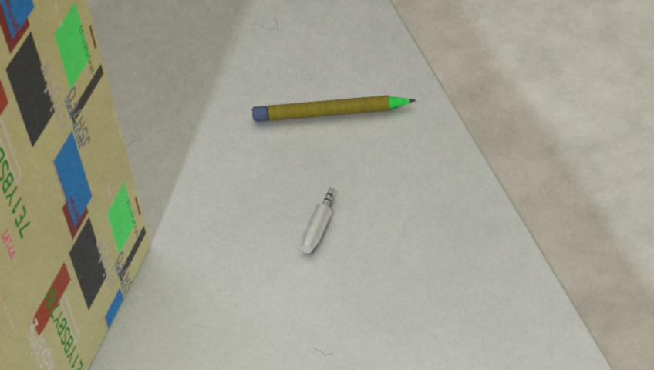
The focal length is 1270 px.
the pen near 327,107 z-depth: 67 cm.
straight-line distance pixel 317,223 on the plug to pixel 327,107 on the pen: 8 cm.
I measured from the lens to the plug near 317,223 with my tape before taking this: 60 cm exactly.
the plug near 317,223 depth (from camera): 60 cm.
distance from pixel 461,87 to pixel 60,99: 108 cm.
